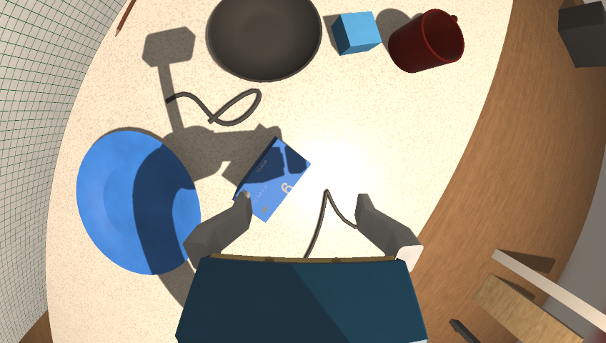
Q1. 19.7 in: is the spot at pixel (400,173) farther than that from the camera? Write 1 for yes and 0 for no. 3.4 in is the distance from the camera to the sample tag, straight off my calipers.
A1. 0

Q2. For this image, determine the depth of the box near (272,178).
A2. 10.4 in

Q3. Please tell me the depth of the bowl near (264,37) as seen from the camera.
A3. 11.4 in

